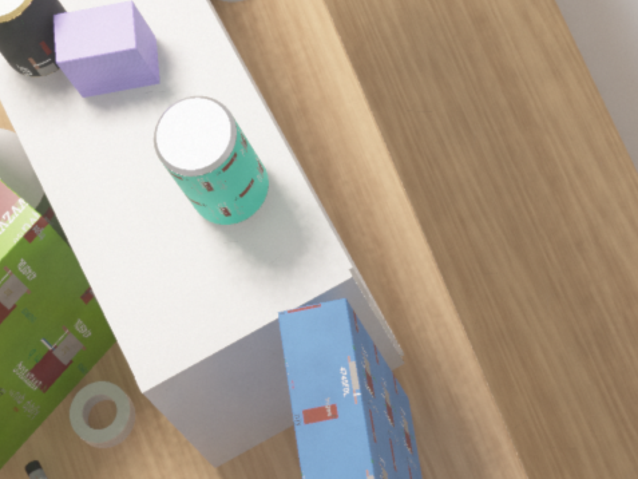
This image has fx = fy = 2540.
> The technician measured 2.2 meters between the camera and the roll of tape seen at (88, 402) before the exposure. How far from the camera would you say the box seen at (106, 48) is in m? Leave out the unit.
2
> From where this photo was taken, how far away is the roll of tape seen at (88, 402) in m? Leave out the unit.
2.2
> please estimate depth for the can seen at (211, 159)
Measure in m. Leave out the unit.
1.89
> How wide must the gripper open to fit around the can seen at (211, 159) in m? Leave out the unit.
0.06
